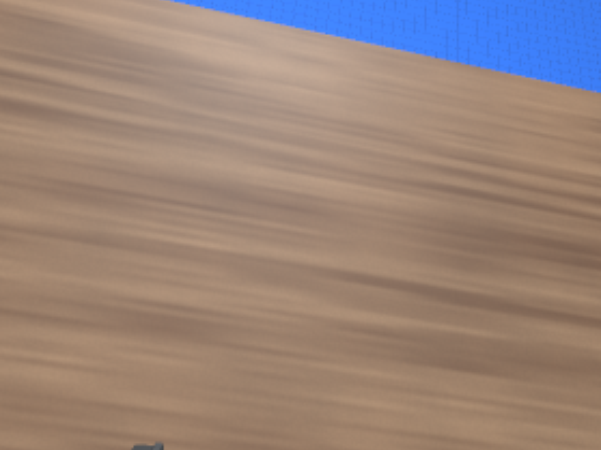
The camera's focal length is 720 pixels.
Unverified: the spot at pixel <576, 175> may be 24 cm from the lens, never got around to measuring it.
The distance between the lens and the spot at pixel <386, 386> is 18 cm.
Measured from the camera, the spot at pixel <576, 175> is 22.3 cm away.
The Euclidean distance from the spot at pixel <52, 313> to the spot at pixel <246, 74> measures 9.1 cm.
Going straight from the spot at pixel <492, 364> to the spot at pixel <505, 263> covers 3.1 cm.
